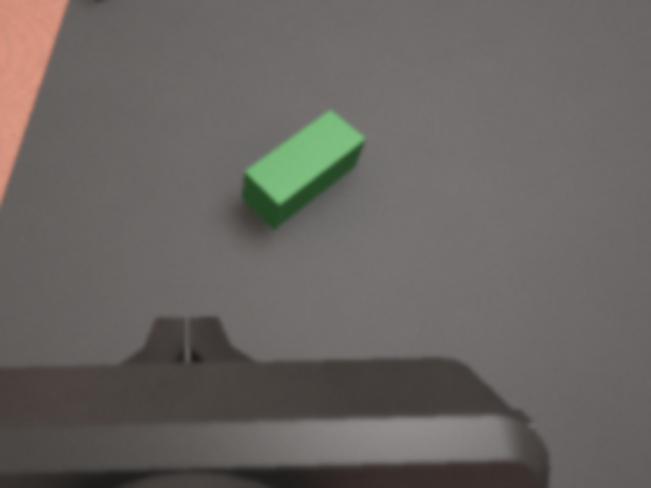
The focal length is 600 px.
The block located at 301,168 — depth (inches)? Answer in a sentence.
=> Measured from the camera, the block located at 301,168 is 18.2 inches away.
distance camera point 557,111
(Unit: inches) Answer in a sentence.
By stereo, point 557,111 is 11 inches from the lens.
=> Point 557,111 is at a depth of 11 inches.
